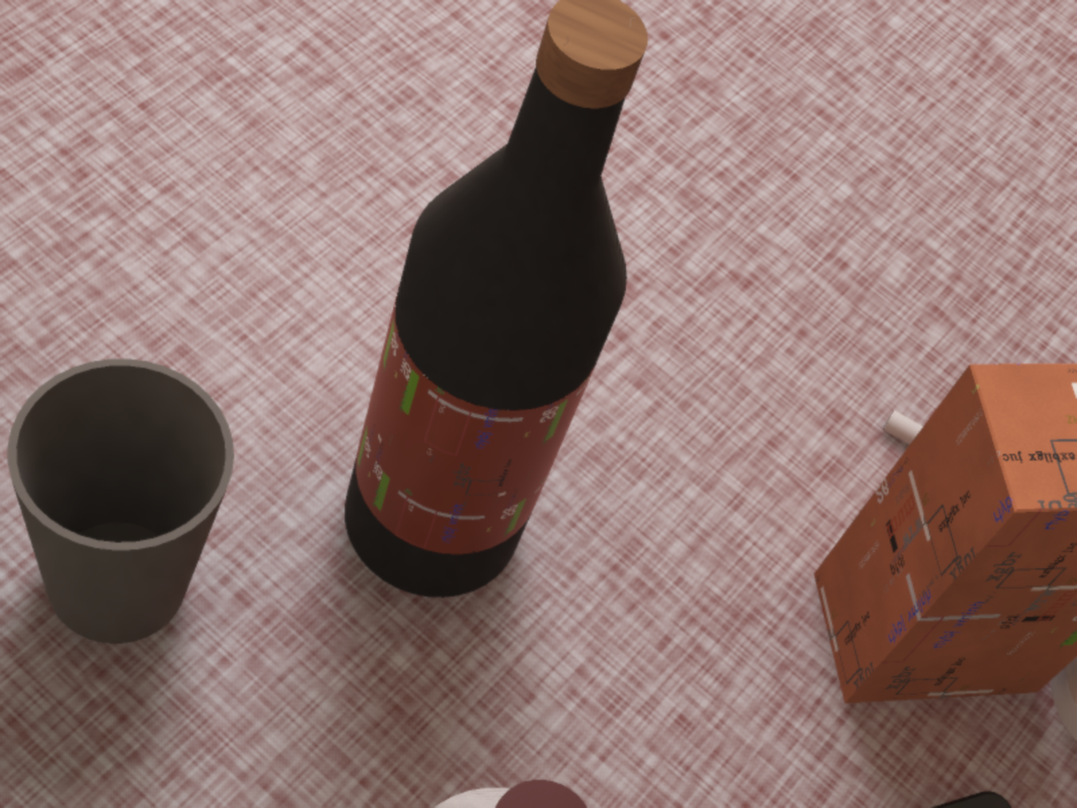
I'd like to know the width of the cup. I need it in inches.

Around 2.9 inches.

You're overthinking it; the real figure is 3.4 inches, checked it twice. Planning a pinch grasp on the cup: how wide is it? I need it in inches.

3.4 inches.

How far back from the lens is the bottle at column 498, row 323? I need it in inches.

Around 27.8 inches.

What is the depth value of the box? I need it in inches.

Around 30.9 inches.

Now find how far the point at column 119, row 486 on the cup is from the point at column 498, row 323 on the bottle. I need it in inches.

Around 9.5 inches.

